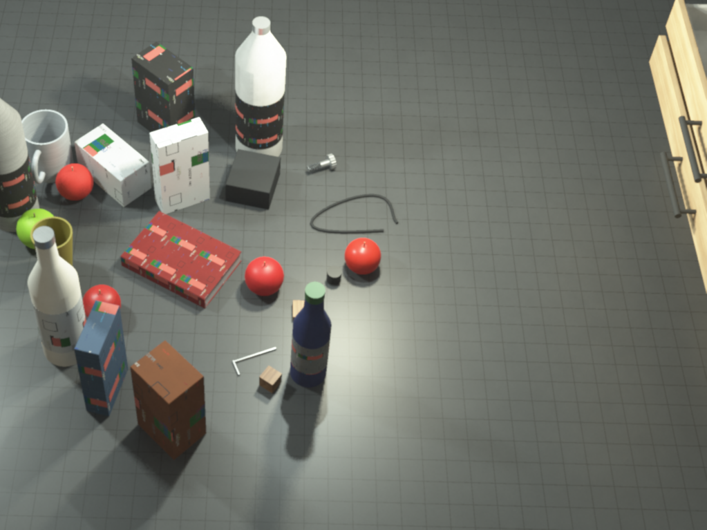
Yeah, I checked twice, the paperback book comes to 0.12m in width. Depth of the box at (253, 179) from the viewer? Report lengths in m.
2.15m
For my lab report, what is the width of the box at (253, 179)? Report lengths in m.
0.09m
